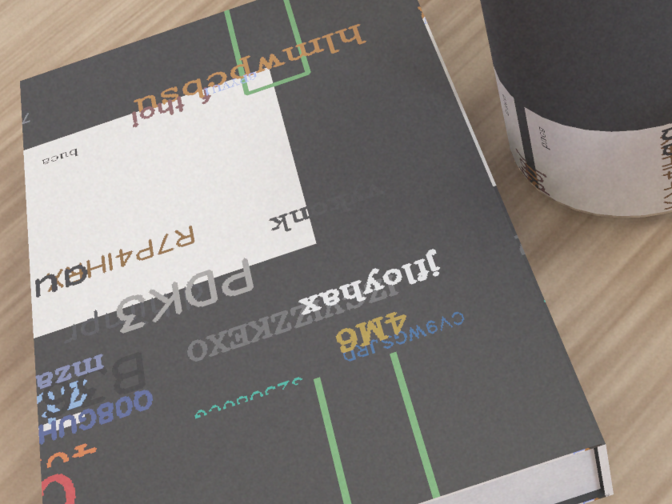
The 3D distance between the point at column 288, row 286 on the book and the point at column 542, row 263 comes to 7.3 cm.
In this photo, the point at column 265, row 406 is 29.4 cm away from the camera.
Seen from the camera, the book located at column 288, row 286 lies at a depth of 31.5 cm.
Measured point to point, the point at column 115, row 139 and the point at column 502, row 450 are 16.6 cm apart.
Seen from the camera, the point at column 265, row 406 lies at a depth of 29.4 cm.
